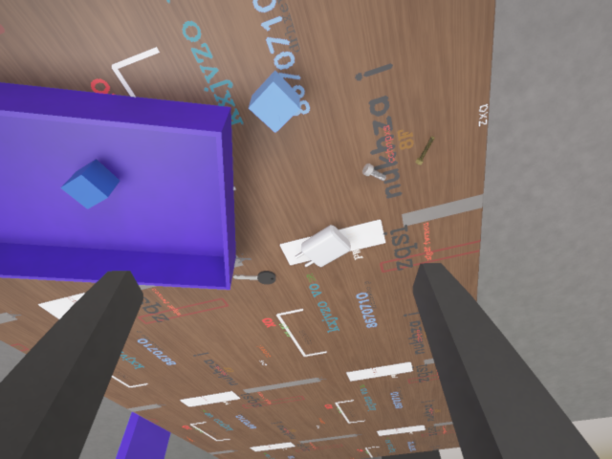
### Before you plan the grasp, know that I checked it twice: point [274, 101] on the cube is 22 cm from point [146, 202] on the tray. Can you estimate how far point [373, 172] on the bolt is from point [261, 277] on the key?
24.4 cm.

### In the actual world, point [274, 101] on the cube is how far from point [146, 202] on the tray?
22 cm.

